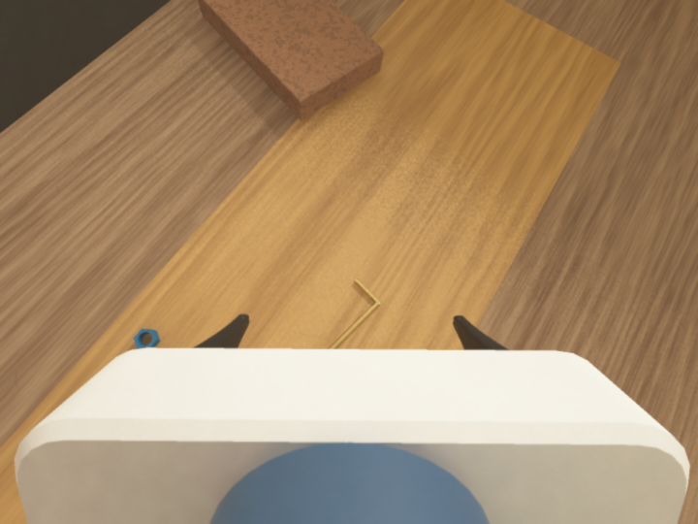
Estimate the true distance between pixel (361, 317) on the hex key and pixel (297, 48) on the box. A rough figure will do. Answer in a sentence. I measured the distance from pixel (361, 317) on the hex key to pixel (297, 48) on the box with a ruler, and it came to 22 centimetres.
The distance from pixel (361, 317) on the hex key to pixel (297, 48) on the box is 22 centimetres.
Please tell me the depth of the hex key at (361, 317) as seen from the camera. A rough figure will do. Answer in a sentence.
The z-distance from the camera to the hex key at (361, 317) is 26 centimetres.
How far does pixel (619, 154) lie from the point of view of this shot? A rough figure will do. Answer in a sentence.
In camera coordinates, pixel (619, 154) has a depth of 33 centimetres.
